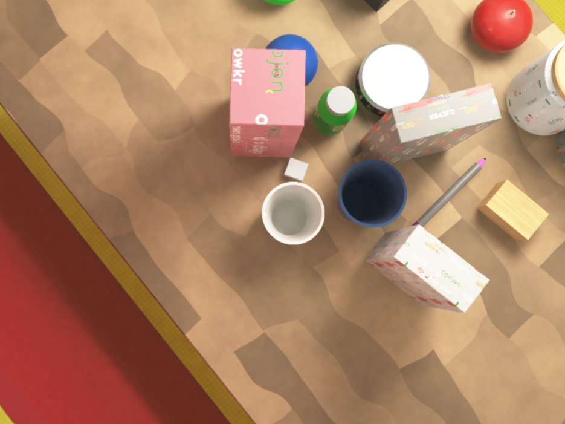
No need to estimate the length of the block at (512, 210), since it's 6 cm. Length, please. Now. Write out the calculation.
Actual size ≈ 6.0 cm (your figure)
Answer: 6.0 cm
